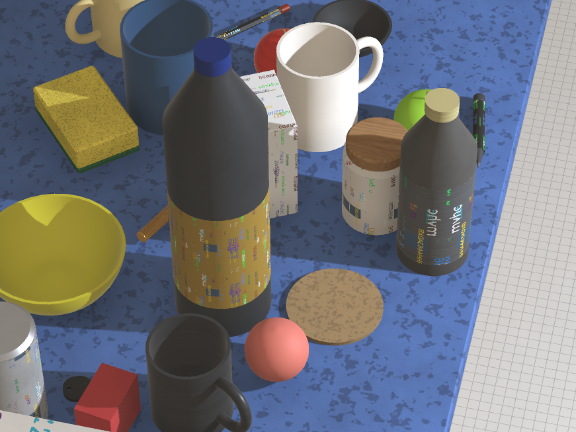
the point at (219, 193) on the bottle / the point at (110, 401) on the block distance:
0.2 m
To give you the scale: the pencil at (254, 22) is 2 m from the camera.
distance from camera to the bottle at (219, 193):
1.61 m
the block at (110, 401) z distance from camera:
1.64 m
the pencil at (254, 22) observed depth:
2 m
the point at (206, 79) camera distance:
1.56 m
